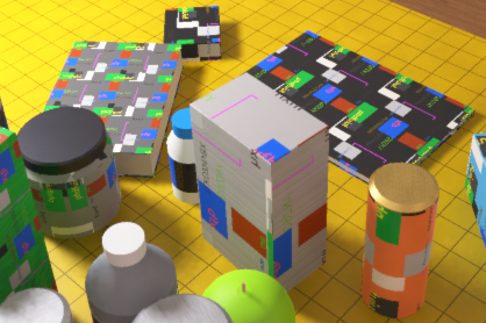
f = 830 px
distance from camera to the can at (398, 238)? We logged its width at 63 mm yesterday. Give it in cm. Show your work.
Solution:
Physical size = 6.3 cm (your figure)
Edge pixels: (365, 237), (432, 244)
Size in the image = √((432 − 365)² + (244 − 237)²) = 67 px
Depth = focal length × physical size / size in the image = 830 × 6.3 / 67 = 78.0 cm
